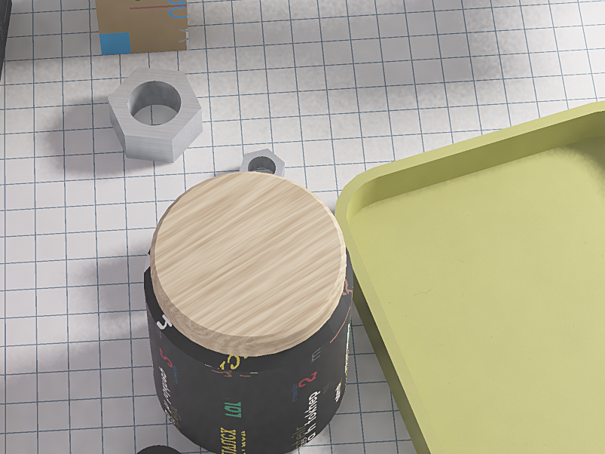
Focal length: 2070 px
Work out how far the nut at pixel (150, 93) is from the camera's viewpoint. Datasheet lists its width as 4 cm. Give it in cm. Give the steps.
True size ≈ 4.0 cm (from the question)
Edges: (109, 110), (201, 119)
Apparent size = sqrt((201 - 109)^2 + (119 - 110)^2) = 92 px
Depth = focal length * true size / apparent size = 2070 * 4.0 / 92 = 90.0 cm
